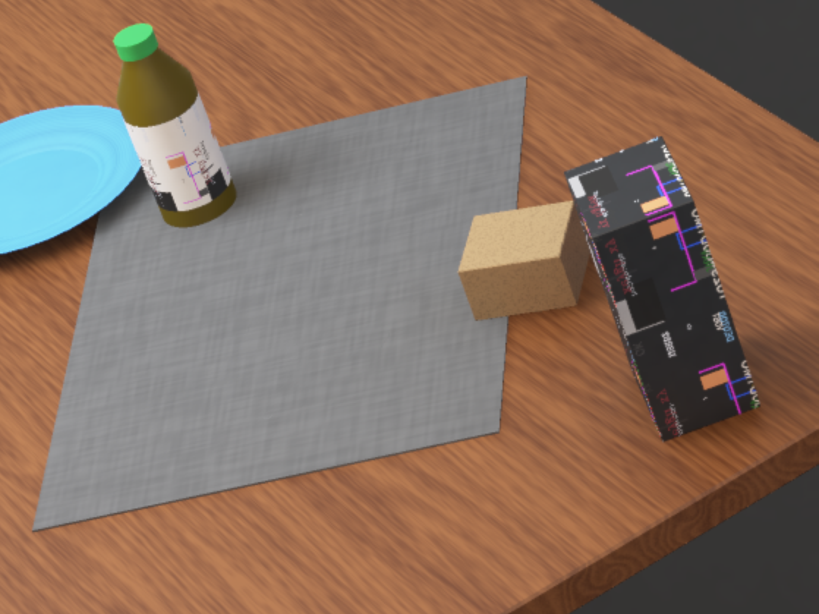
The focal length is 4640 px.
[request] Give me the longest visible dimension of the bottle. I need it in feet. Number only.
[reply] 0.5
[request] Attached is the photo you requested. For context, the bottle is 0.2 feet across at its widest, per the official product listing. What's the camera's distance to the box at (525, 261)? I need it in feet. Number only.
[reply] 10.9
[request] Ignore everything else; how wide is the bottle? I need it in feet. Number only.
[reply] 0.2
